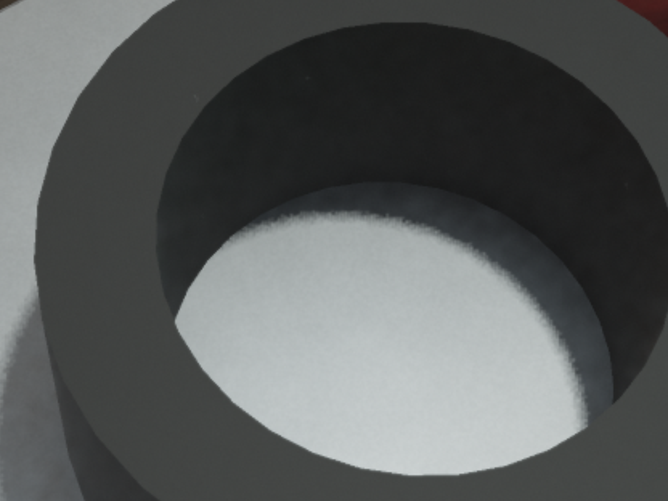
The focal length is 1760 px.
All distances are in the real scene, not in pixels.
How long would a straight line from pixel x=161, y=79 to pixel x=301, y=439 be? 2.6 inches
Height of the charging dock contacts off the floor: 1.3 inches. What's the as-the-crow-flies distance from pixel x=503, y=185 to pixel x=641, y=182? 1.6 inches
